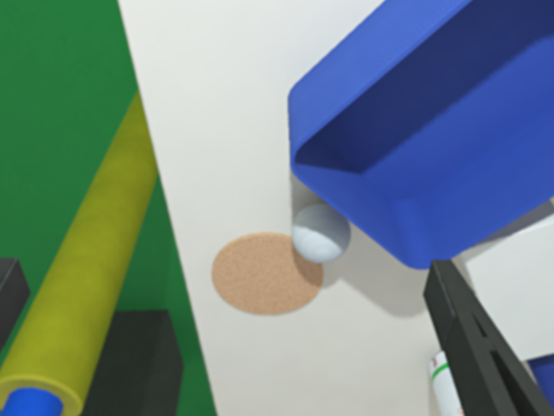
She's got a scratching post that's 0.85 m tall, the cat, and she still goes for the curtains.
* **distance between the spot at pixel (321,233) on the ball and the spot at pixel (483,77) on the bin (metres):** 0.14
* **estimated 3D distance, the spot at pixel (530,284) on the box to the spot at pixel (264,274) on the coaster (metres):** 0.19
